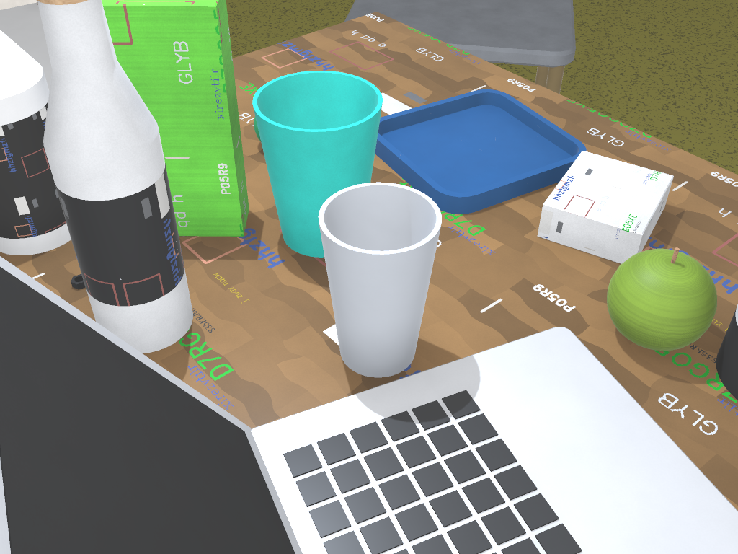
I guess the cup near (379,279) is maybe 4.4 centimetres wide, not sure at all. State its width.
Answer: 5.7 centimetres
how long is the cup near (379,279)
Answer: 11.4 centimetres
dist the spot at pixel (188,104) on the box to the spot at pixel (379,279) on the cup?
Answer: 19.4 centimetres
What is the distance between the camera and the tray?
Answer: 67.5 centimetres
